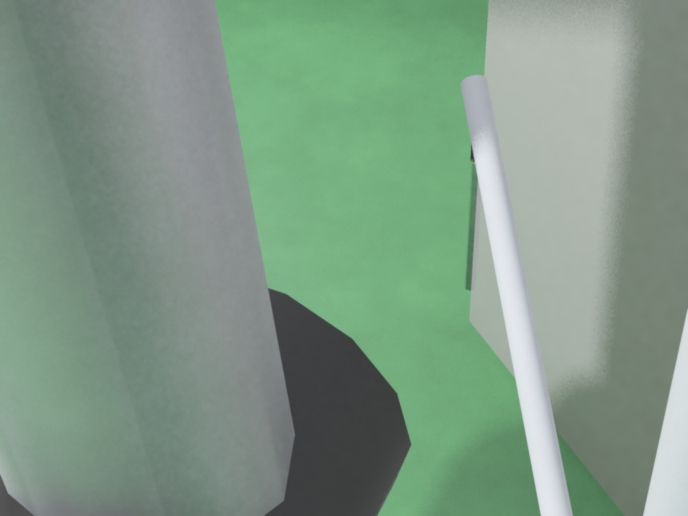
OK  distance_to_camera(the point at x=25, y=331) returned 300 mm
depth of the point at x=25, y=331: 300 mm
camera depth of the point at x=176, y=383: 319 mm
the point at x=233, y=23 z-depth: 789 mm
